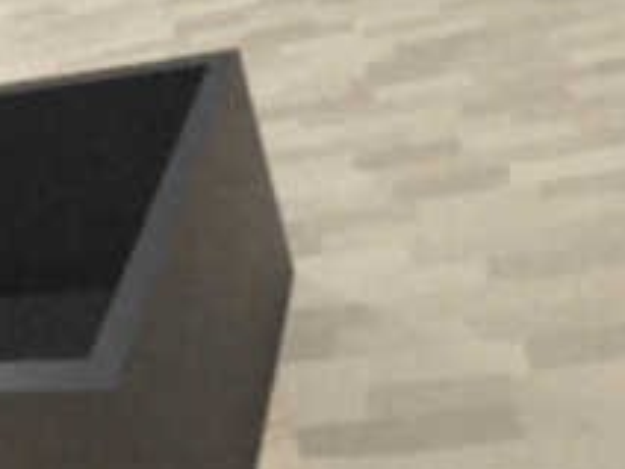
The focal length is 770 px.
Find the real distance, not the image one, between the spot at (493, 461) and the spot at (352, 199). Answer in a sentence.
They're about 0.132 m apart.
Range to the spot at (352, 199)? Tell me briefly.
0.309 m.
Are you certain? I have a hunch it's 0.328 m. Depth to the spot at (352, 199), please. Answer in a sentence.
The depth is 0.309 m.
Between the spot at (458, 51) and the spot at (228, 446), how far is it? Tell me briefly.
About 0.254 m apart.
